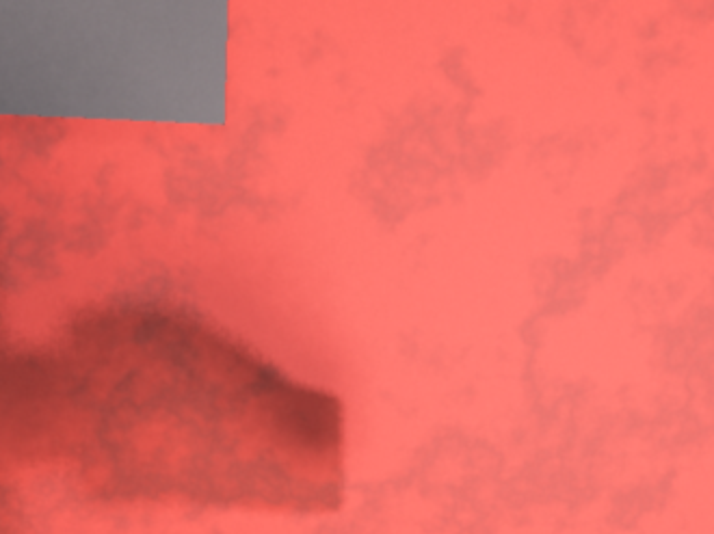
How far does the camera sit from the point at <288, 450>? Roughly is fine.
7 inches

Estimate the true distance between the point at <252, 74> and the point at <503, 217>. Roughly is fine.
2 inches

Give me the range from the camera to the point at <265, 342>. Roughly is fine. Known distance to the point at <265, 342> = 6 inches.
6 inches

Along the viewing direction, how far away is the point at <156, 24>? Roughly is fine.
5 inches

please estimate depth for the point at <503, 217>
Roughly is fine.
6 inches

